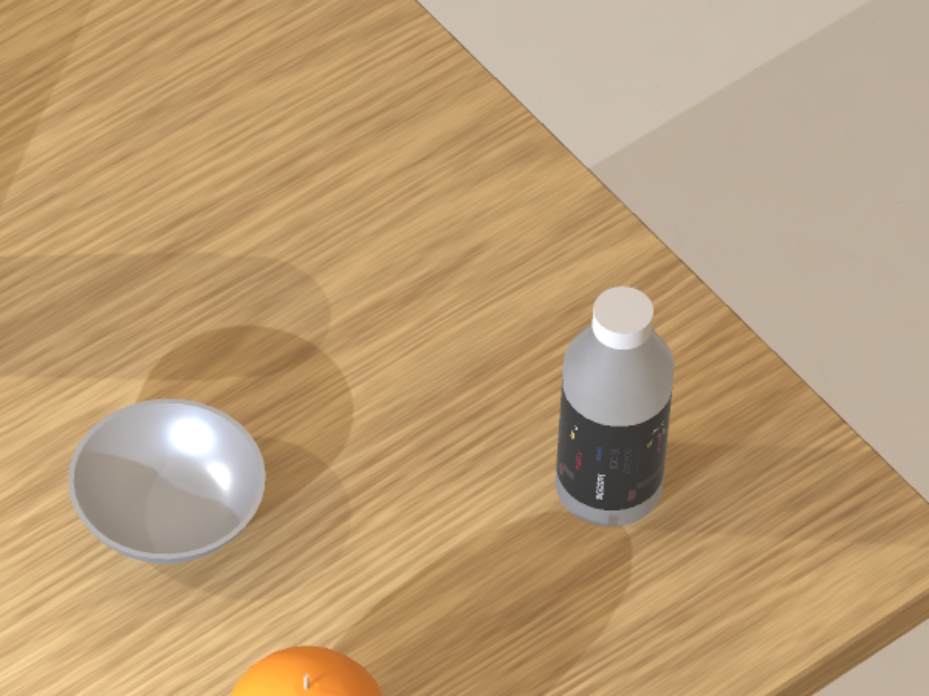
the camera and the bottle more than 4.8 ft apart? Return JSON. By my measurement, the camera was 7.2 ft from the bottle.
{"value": true}

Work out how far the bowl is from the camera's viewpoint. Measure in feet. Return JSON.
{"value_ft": 7.5}

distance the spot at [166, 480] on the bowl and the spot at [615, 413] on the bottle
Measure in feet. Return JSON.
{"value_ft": 0.8}

